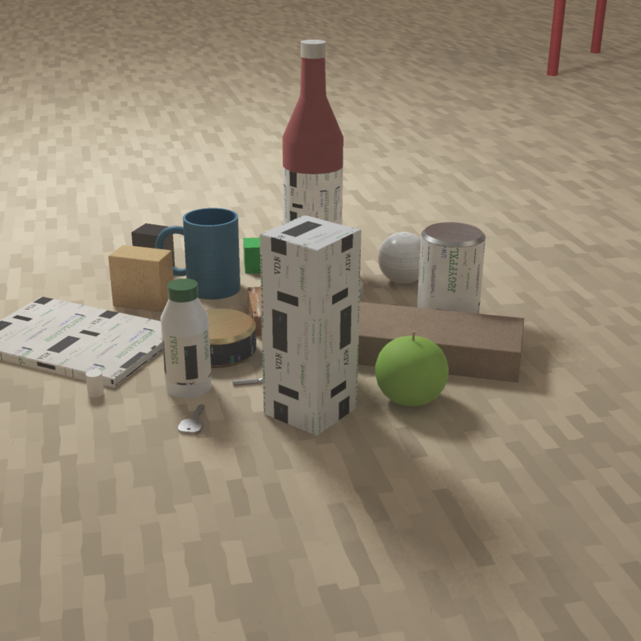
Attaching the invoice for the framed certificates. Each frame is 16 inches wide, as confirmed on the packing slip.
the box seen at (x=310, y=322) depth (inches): 34
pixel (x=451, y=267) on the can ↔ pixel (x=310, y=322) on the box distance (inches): 11
